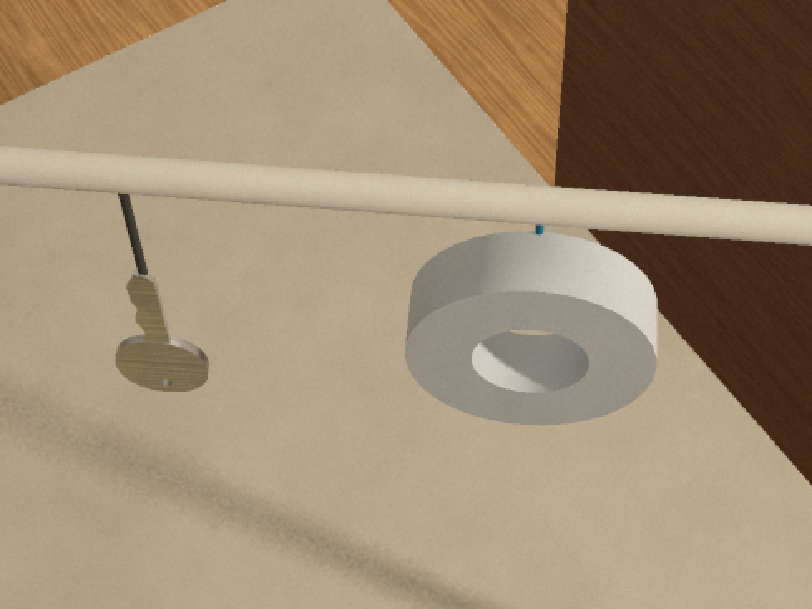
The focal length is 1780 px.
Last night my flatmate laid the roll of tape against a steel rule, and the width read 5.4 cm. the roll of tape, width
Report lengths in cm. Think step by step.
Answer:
True span = 5.4 cm (from the question)
So the width is 5.4 cm.
